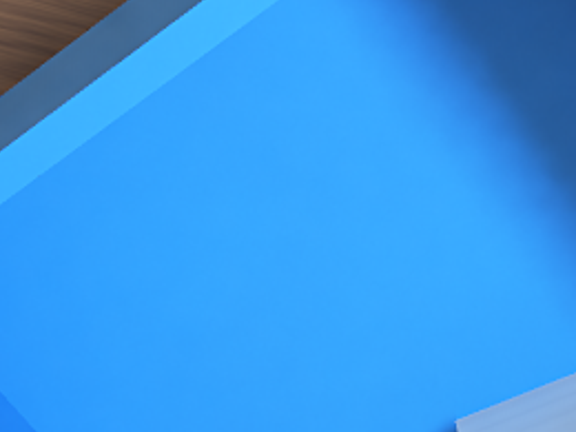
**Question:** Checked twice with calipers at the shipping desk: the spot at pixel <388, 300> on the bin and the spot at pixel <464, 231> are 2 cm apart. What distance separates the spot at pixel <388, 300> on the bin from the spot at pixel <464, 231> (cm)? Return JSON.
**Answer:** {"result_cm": 2}

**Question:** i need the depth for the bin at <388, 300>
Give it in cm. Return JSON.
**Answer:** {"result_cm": 27.7}

